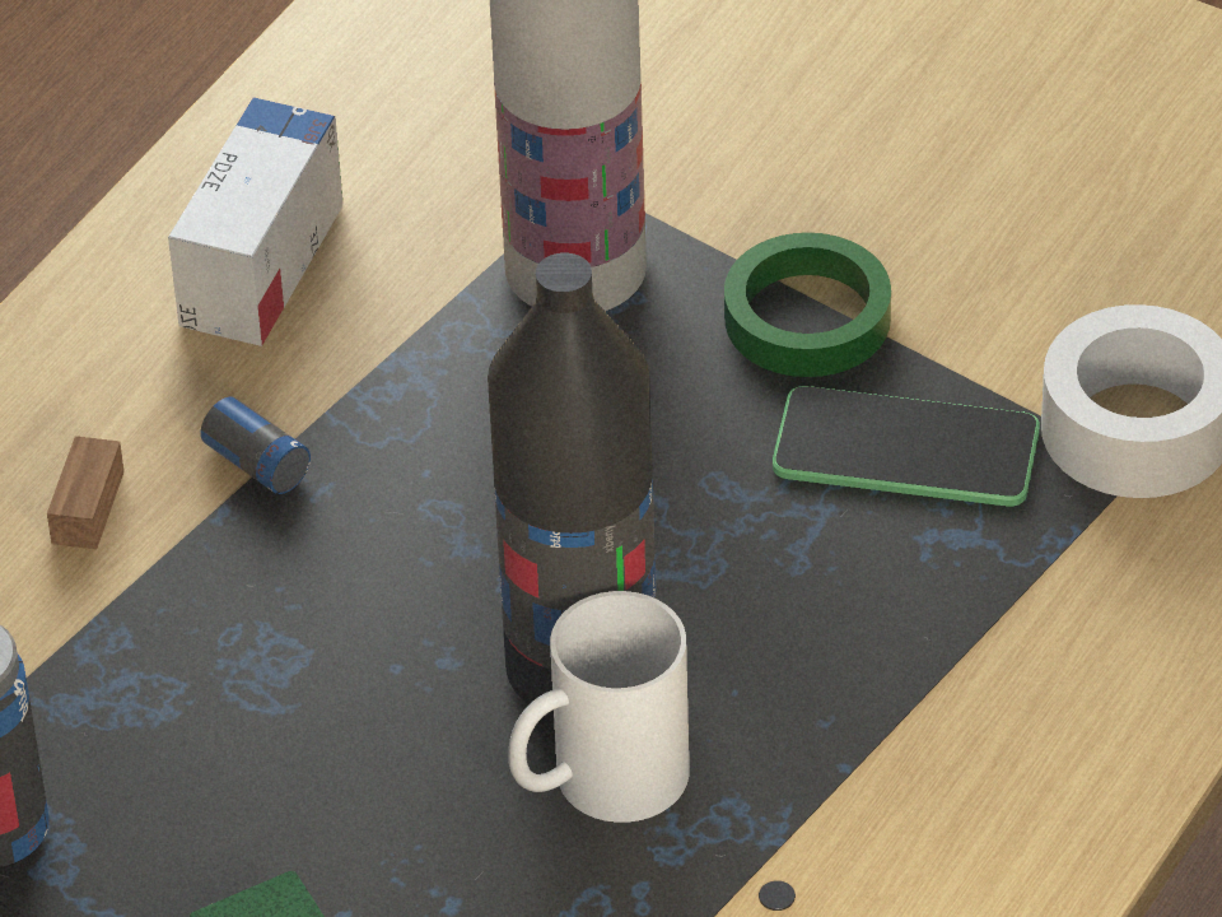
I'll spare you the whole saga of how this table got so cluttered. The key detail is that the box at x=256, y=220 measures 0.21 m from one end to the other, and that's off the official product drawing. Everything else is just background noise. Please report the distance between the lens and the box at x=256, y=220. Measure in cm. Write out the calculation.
Real size = 21.0 cm, as given
Edges: (193, 329), (318, 112)
Size in the image = sqrt((318 - 193)**2 + (329 - 112)**2) = 250 px
Focal length ~ 5120 px
Distance = focal length * real size / size in the image = 5120 * 21.0 / 250 = 430.1 cm
